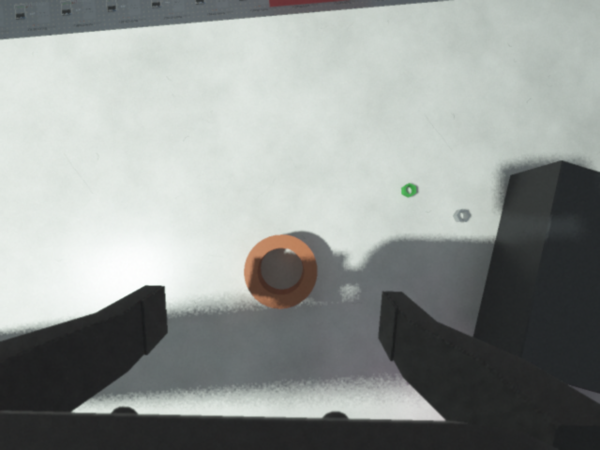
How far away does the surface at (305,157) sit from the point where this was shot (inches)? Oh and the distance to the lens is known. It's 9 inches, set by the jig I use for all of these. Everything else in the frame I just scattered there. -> 9 inches.
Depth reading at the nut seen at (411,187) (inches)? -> About 9 inches.
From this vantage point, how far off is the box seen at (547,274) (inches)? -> About 7.2 inches.
